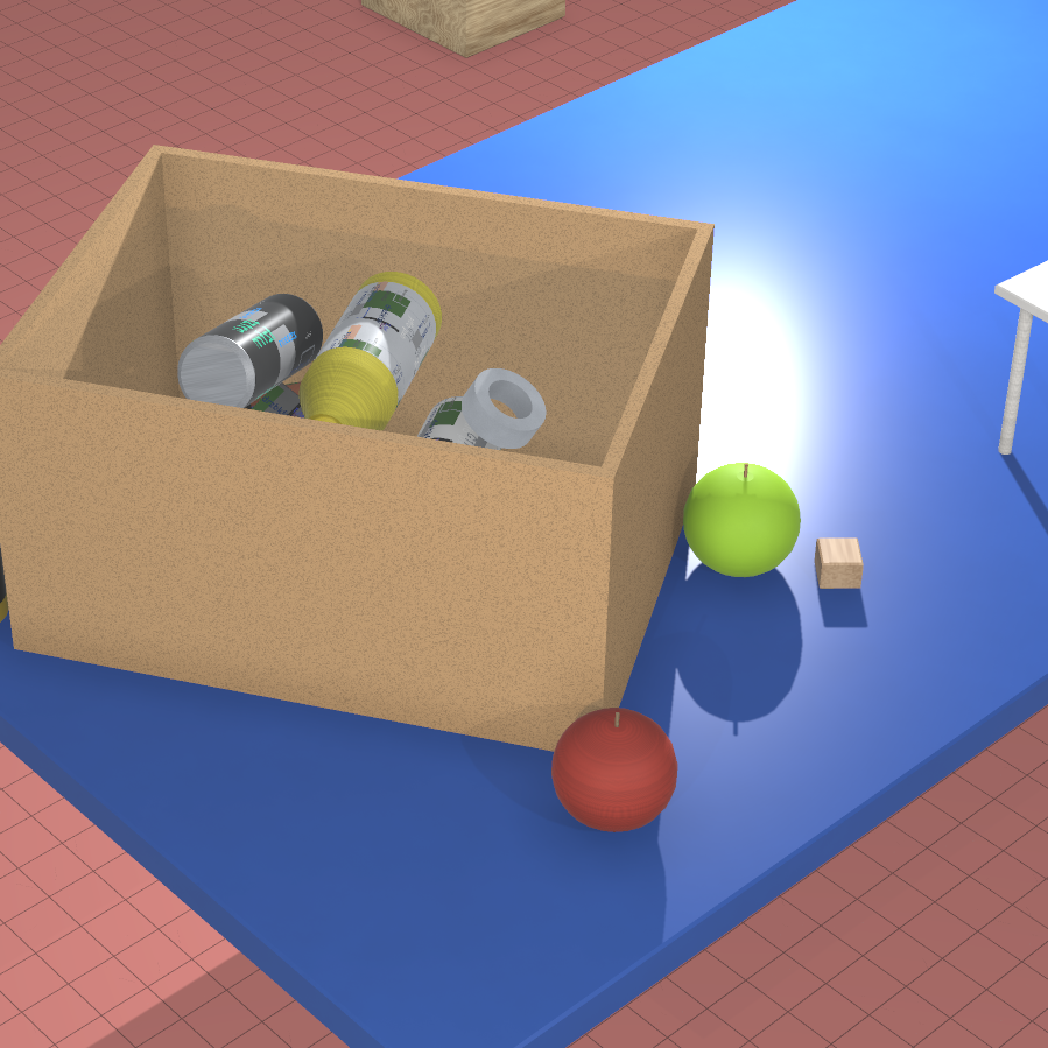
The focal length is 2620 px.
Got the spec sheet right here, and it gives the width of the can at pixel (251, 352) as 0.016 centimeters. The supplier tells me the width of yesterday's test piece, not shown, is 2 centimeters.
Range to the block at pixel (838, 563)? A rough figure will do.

178 centimeters

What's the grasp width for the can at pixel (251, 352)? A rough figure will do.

That 0.016 centimeters doesn't fit this picture. I'd estimate 5 centimeters.

